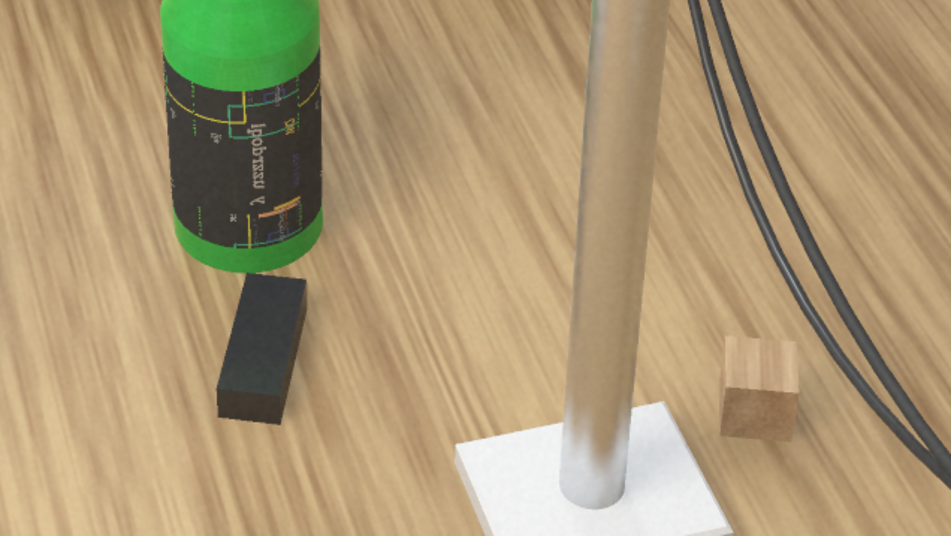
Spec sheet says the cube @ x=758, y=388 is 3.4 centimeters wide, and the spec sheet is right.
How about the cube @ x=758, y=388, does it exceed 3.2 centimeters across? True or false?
True
